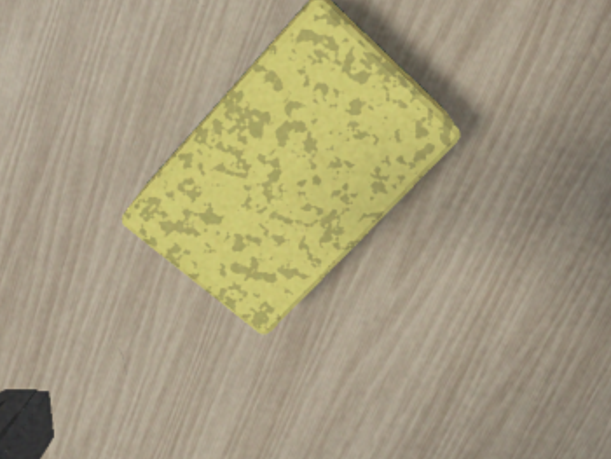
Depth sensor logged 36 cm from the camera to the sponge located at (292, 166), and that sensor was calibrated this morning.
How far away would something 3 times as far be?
It works out to 108 cm.
